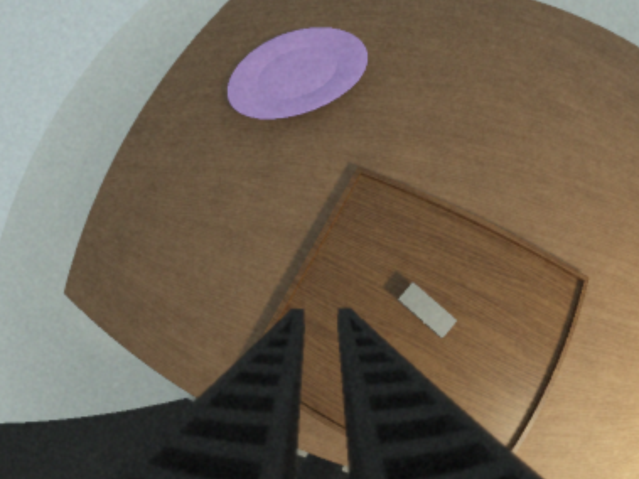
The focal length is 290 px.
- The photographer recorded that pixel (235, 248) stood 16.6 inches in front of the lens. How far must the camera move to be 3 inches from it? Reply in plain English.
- That comes to 13.6 inches.
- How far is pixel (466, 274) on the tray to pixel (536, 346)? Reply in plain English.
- 5.5 inches
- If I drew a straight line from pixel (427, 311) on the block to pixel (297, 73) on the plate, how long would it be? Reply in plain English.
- 19.2 inches
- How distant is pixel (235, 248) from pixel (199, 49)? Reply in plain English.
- Straight line: 25.9 inches.
